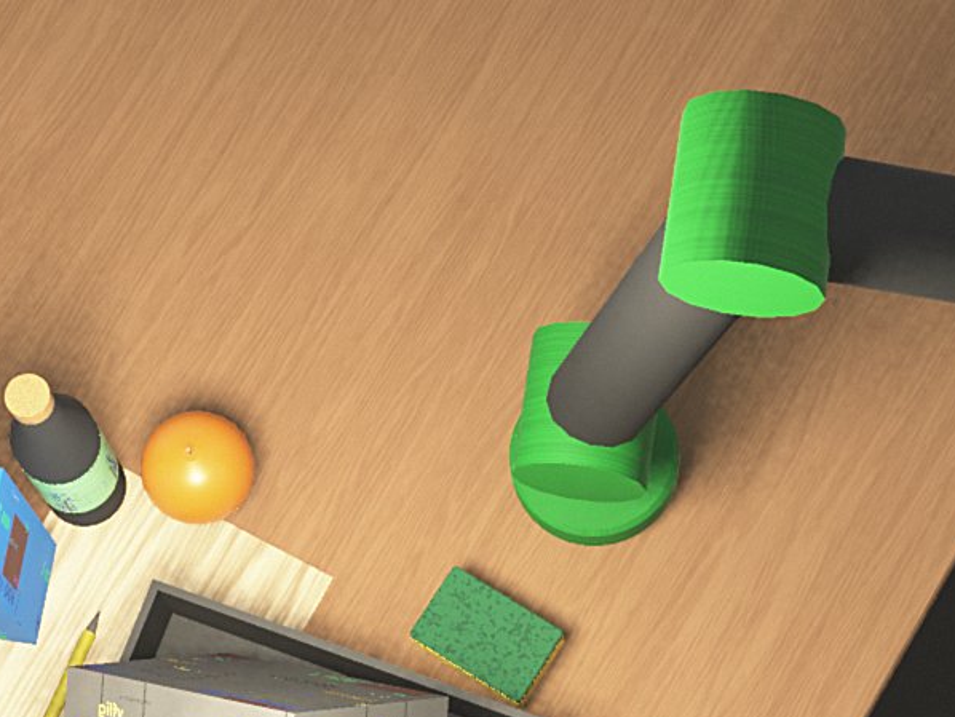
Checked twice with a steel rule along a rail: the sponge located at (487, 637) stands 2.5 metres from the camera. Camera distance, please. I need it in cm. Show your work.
Depth = 250.0 cm (your figure)
Answer: 250.0 cm
